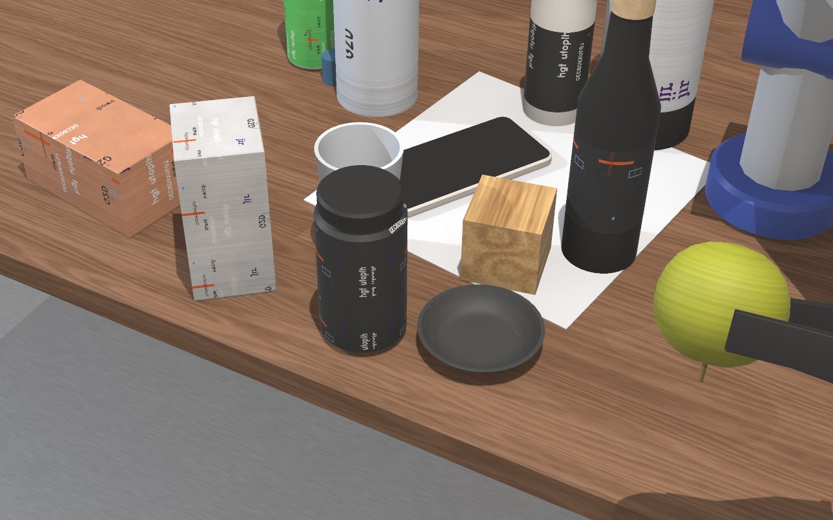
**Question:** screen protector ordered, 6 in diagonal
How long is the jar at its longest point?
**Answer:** 5.3 in

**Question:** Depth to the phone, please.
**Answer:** 41.2 in

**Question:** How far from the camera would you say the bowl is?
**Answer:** 35.3 in

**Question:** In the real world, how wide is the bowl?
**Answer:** 3.6 in

